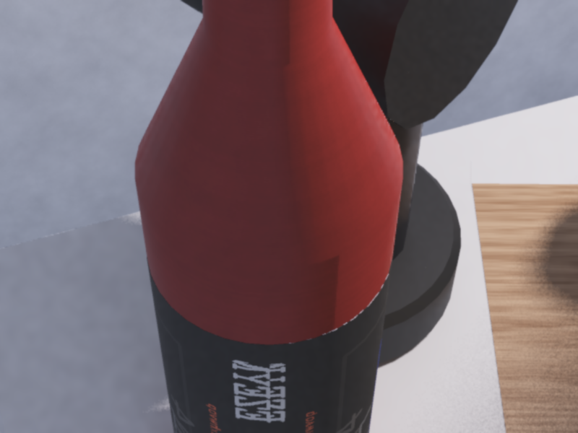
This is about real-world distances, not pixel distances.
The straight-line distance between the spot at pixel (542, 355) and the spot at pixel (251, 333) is 219 mm.
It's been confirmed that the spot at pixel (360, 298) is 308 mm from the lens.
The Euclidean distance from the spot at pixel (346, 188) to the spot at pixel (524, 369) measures 231 mm.
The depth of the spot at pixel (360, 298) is 308 mm.
